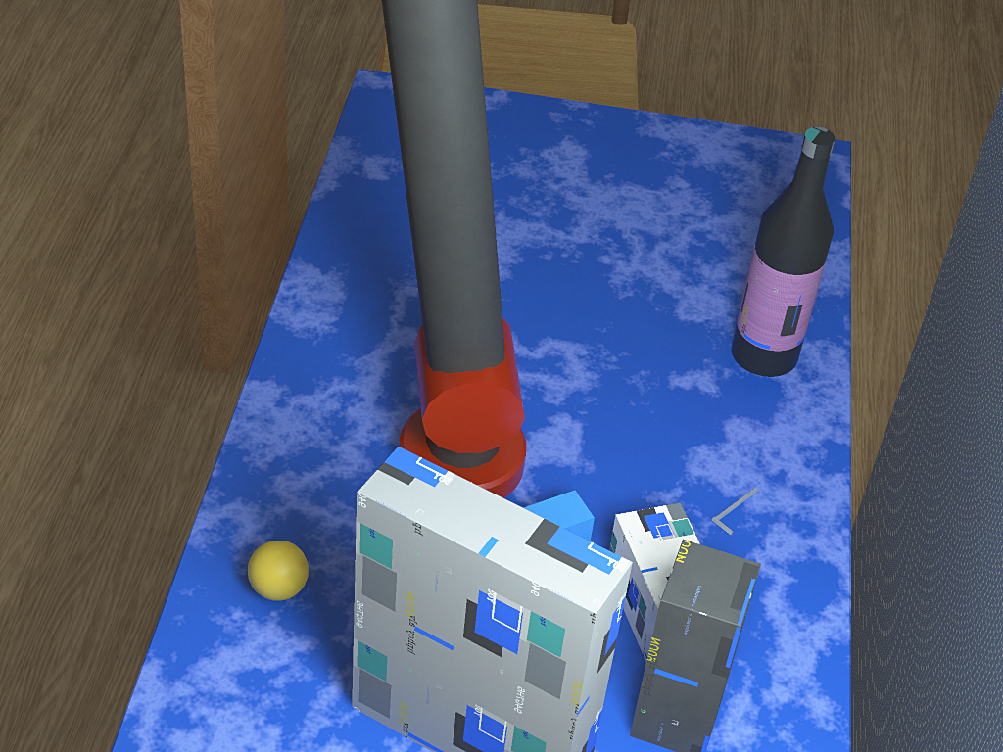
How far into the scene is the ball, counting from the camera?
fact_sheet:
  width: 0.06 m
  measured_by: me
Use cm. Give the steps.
Real span ≈ 6.0 cm (your figure)
Endpoints: (248, 570), (308, 570)
Span in the image = 308 − 248 = 60 px
Focal length ≈ 1710 px
Depth = focal length × real span ÷ span in the image = 1710 × 6.0 ÷ 60 = 171.0 cm
